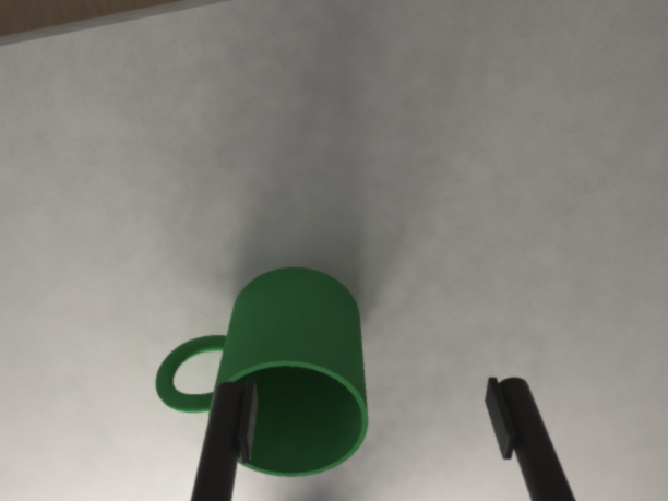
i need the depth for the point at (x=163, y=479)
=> 461 mm
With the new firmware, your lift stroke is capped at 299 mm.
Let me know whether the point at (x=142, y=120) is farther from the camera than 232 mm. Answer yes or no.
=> yes
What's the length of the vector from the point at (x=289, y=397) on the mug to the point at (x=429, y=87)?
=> 207 mm
